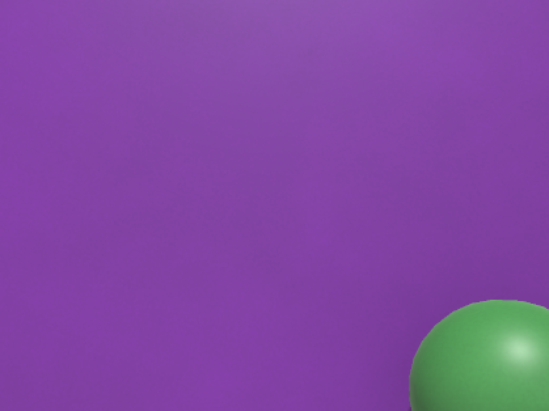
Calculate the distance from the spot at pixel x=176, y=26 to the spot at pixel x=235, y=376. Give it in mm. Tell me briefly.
Straight line: 88 millimeters.
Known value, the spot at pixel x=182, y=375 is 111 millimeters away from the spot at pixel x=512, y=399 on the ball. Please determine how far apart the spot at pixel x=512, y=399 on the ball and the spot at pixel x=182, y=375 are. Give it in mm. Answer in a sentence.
I get 111 millimeters.
